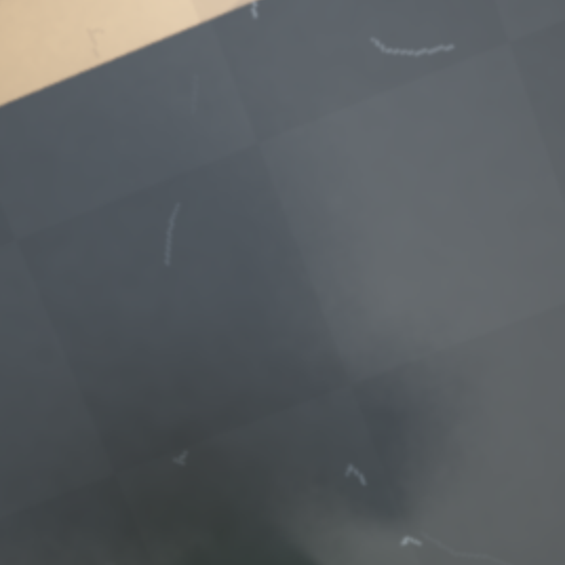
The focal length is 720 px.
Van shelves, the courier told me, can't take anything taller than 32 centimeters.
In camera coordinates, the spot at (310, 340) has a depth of 12 centimeters.
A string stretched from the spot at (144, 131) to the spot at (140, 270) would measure 2 centimeters.
